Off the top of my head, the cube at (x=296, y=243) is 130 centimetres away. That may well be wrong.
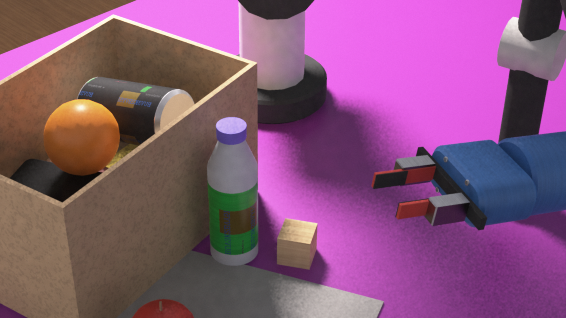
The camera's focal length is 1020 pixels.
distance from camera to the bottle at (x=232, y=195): 102.2 centimetres.
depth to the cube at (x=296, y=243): 105.9 centimetres.
